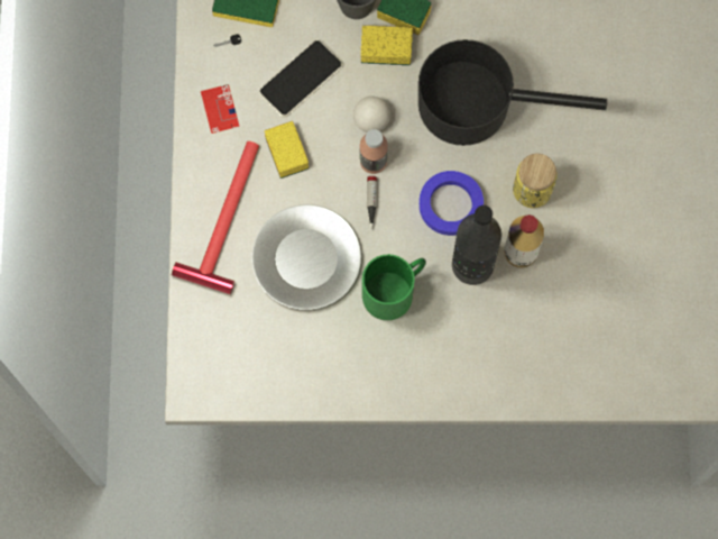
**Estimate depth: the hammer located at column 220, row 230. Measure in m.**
Around 3.26m.

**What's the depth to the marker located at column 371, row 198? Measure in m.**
Around 3.28m.

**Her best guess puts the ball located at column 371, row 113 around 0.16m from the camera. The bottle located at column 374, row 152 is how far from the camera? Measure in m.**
Around 3.22m.

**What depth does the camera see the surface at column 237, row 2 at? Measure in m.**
Around 3.38m.

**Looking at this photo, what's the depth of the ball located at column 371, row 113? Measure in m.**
Around 3.28m.

